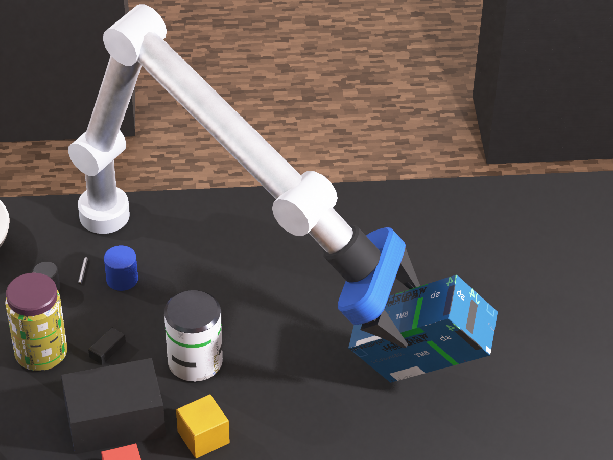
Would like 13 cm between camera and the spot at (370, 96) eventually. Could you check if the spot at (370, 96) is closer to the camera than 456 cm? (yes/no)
Yes.
